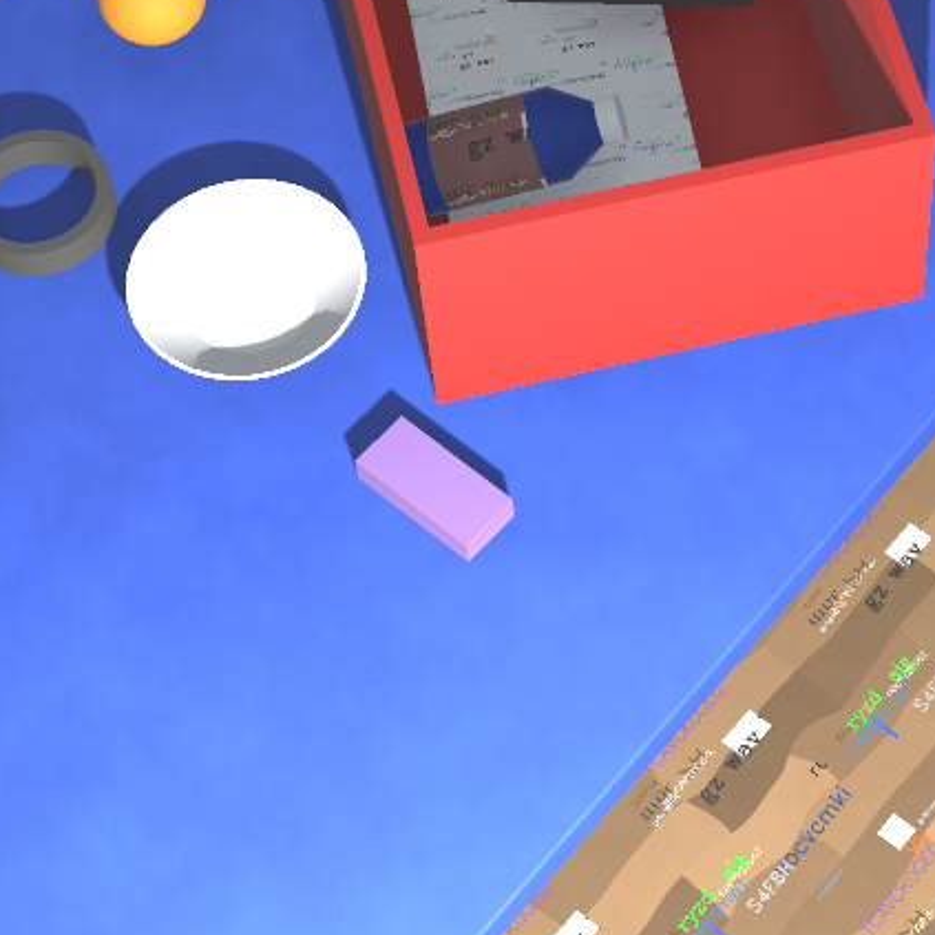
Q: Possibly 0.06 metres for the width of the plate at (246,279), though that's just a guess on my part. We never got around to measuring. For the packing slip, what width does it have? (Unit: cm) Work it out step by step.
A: Distance from the camera ≈ 196.6 cm
Edge pixels: (127, 279), (363, 279)
Size in the image = 363 - 127 = 236 px
Focal length ≈ 3260 px
Actual size = distance from the camera * size in the image / focal length = 196.6 * 236 / 3260 = 14.2 cm
